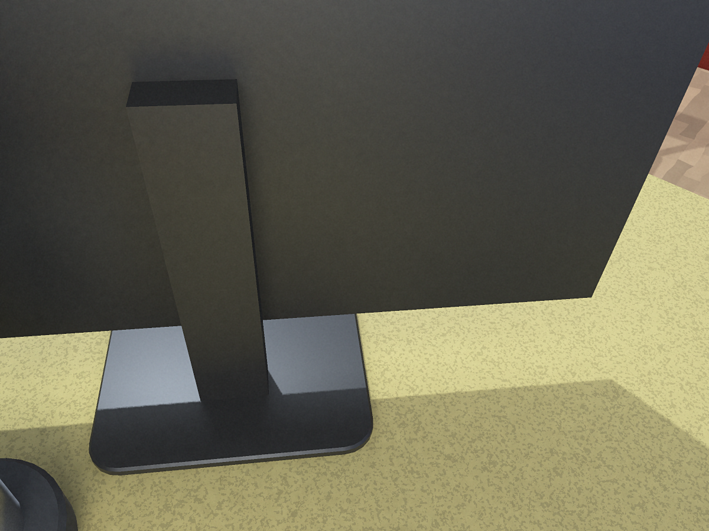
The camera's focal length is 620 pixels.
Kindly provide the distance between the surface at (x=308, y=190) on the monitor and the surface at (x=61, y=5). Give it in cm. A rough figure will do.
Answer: ~17 centimeters
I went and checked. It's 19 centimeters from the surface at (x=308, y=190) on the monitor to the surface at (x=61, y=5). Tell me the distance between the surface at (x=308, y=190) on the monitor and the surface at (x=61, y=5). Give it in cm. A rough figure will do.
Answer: 19 centimeters
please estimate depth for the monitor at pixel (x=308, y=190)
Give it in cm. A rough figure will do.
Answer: ~45 centimeters
